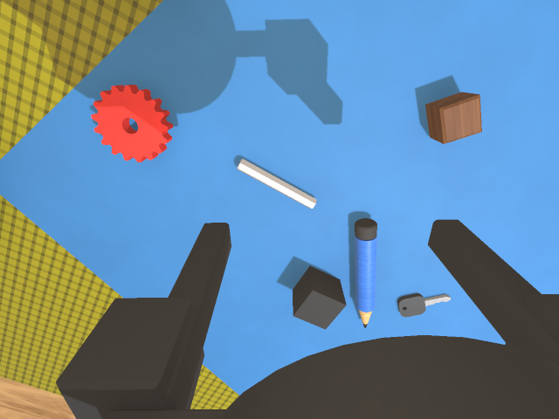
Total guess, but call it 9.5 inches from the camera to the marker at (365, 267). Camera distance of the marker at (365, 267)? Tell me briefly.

The camera is separated from the marker at (365, 267) by 9 inches.

